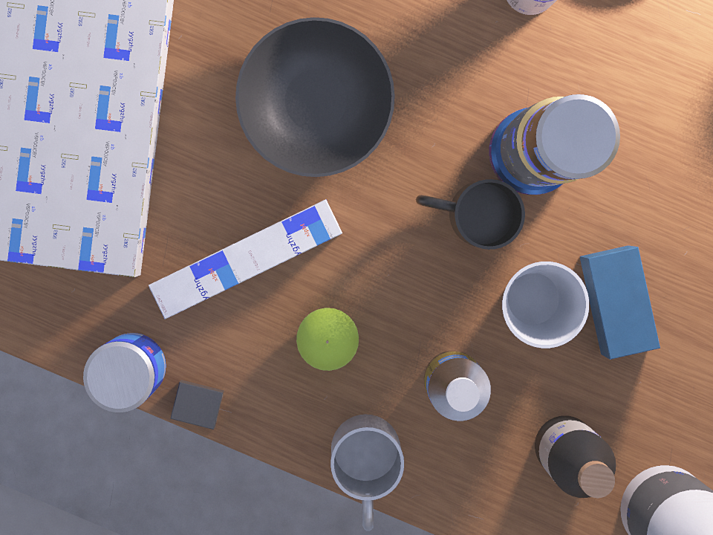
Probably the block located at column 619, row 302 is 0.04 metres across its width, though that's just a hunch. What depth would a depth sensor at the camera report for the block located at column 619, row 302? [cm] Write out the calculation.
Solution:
True size ≈ 5.6 cm
Edge pixels: (591, 308), (649, 295)
Size in pixels = √((649 − 591)² + (308 − 295)²) = 59 px
Focal length ≈ 1830 px
Depth = focal length × true size / size in pixels = 1830 × 5.6 / 59 = 173.7 cm
